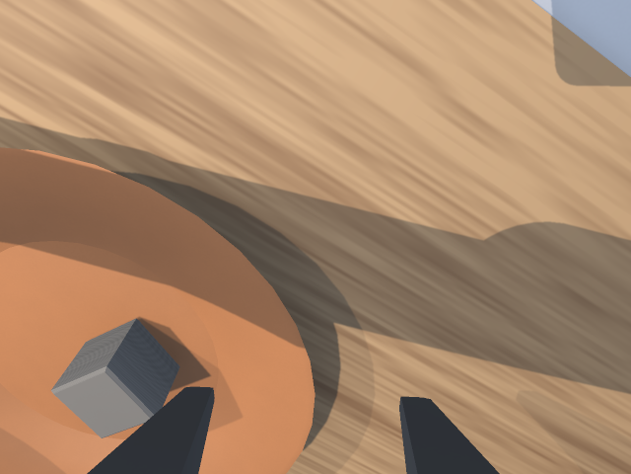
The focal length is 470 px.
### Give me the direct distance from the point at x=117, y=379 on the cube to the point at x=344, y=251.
10.5 centimetres

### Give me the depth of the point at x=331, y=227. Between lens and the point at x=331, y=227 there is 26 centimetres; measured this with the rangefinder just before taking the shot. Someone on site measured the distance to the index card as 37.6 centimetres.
26 centimetres

